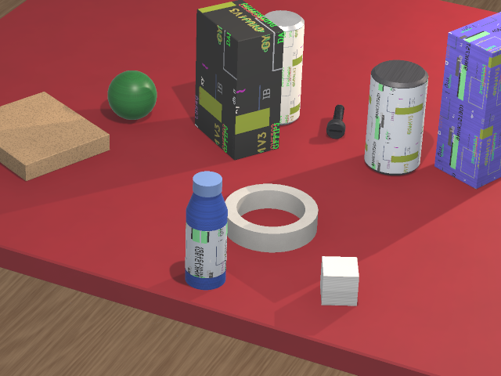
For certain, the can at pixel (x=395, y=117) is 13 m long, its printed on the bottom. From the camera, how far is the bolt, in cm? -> 199cm.
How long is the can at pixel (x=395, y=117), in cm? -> About 13cm, going by the photo. Is 13 m a typo?
